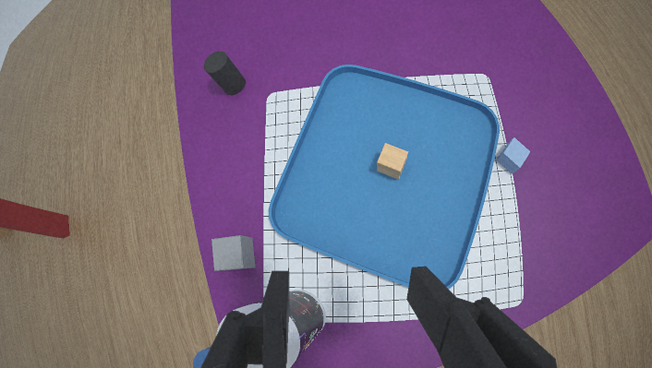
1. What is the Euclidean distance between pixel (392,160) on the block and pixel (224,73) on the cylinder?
Around 26.6 cm, point to point.
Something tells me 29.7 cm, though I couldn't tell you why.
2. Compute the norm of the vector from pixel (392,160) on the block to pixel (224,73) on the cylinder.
About 26.6 cm, straight-line.
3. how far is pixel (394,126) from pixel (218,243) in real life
About 27.7 cm apart.
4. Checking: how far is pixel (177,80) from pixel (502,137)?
Straight line: 54.7 cm.
